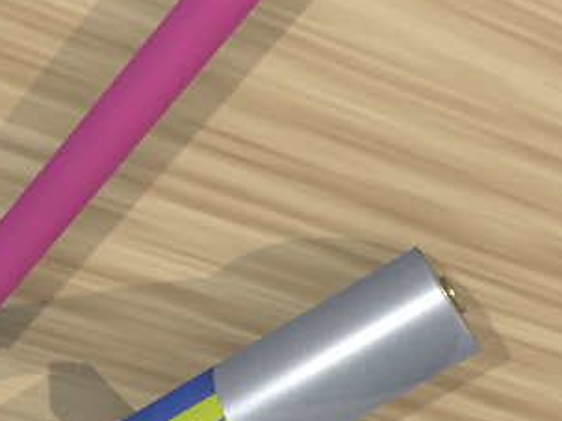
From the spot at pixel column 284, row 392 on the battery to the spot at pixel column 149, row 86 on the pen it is 6 centimetres.
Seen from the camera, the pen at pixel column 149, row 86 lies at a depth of 12 centimetres.
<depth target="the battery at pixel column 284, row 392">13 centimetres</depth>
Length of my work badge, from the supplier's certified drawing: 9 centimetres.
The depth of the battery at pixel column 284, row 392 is 13 centimetres.
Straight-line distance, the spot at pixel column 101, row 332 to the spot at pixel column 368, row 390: 5 centimetres.
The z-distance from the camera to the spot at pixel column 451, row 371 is 15 centimetres.
